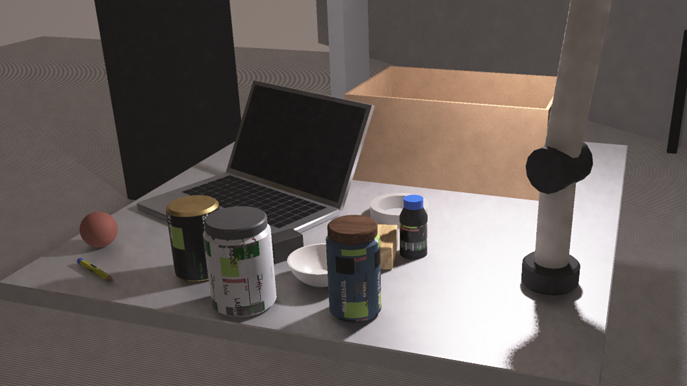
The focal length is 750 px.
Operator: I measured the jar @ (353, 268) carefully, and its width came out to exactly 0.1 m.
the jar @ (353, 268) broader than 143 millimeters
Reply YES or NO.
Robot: NO
